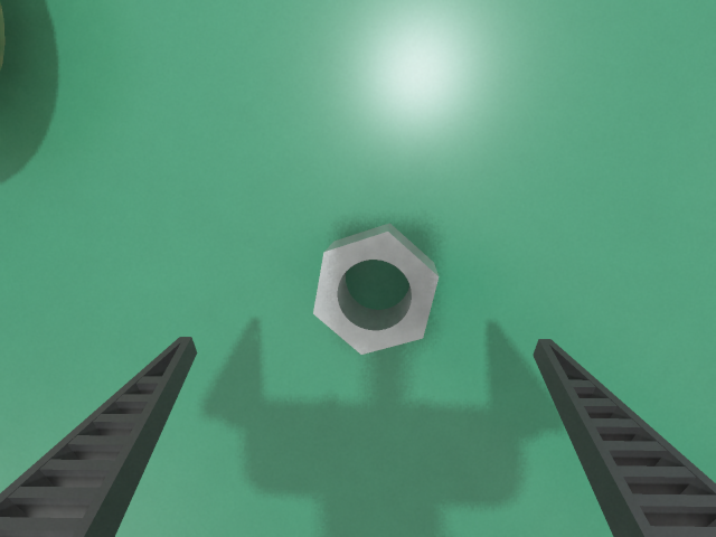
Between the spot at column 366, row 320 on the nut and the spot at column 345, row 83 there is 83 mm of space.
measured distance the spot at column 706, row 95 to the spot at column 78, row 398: 271 mm
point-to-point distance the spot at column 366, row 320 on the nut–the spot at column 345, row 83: 83 mm
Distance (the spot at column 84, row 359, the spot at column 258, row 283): 91 mm
